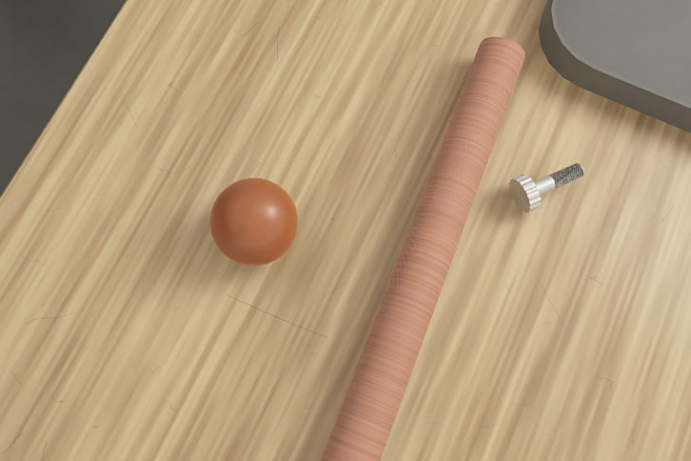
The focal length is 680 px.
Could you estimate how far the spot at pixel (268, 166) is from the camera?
Somewhere near 35.9 cm.
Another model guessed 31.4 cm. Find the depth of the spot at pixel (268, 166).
Looks like 35.9 cm.
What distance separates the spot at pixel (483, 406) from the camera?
I'd say 33.5 cm.
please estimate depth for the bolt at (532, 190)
34.4 cm or so.
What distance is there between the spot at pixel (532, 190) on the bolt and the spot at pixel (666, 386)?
About 11.5 cm apart.
